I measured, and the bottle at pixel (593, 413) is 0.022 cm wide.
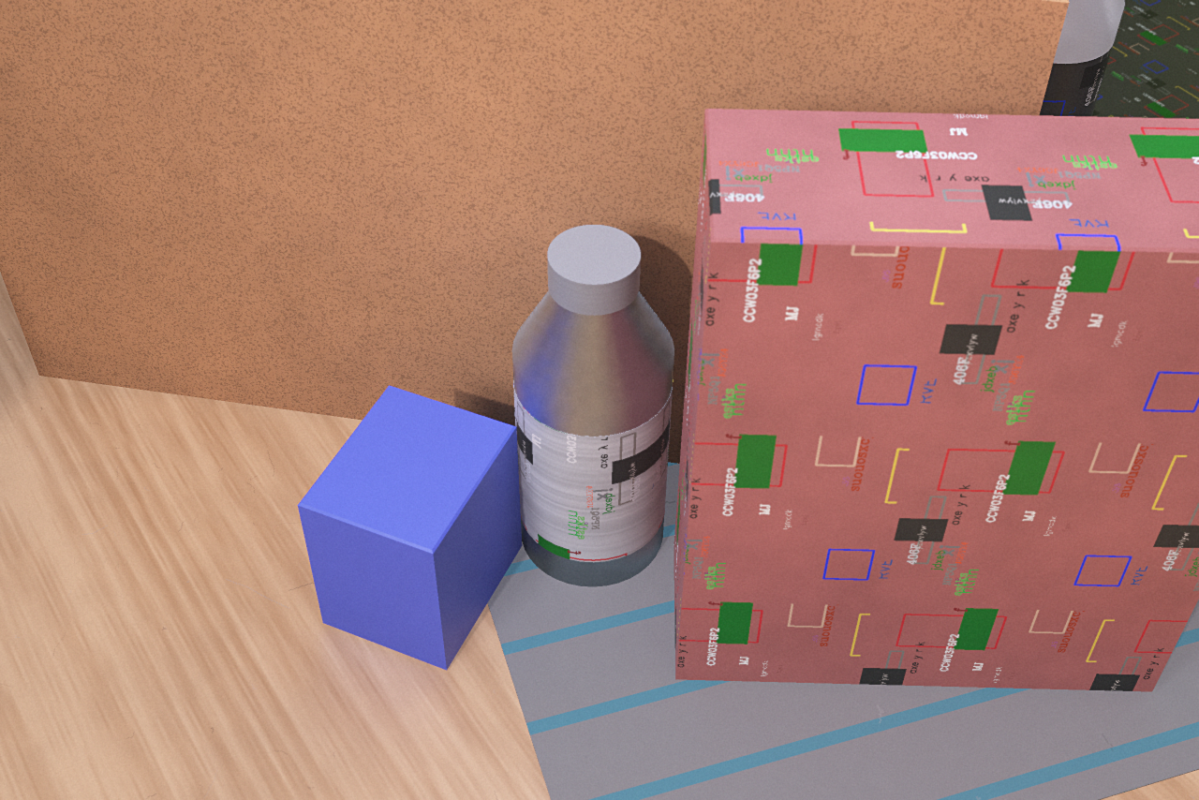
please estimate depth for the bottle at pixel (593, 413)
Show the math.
0.022 cm can't be right, so I'll go by the picture.
Physical size ≈ 5.3 cm
Edge pixels: (514, 406), (671, 406)
Apparent size = 671 − 514 = 157 px
Focal length ≈ 1450 px
Depth = focal length × physical size / apparent size = 1450 × 5.3 / 157 = 48.9 cm
